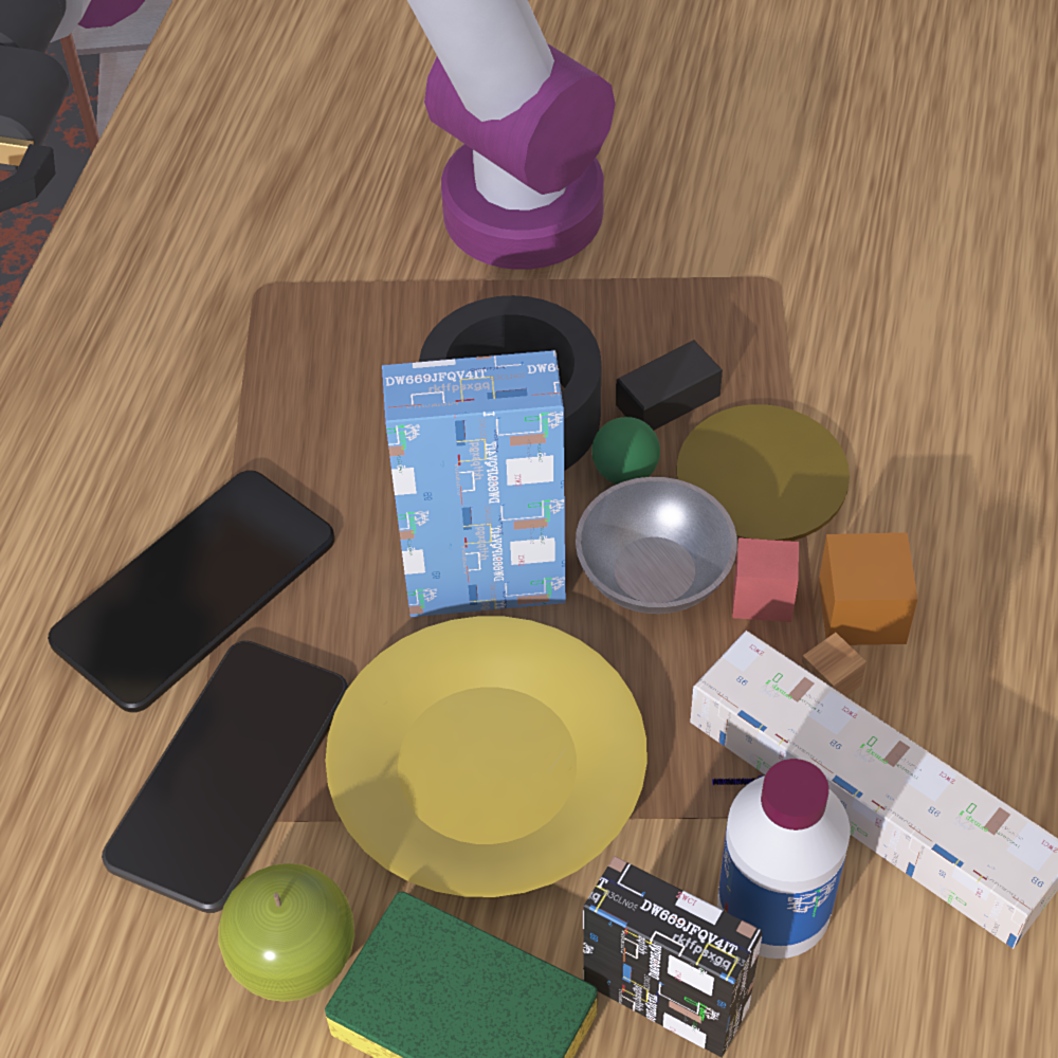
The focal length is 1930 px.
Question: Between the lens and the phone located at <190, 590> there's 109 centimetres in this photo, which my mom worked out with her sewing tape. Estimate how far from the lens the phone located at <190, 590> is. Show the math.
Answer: Distance from the camera = 109.0 cm (given)
So the depth is 109.0 cm.
